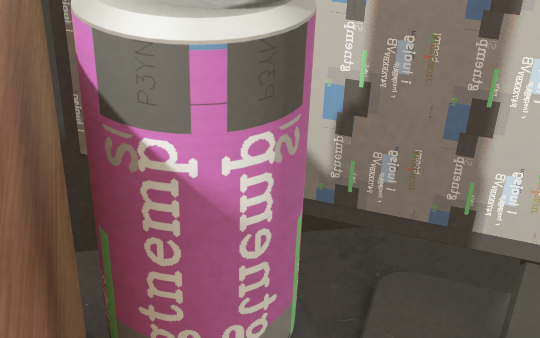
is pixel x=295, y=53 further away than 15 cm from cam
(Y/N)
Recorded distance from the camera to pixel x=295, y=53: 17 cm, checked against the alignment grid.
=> Y
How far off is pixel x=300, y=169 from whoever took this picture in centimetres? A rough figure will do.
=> 19 cm
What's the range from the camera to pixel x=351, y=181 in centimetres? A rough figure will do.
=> 35 cm
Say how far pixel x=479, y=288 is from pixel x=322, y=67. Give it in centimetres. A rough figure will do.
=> 21 cm
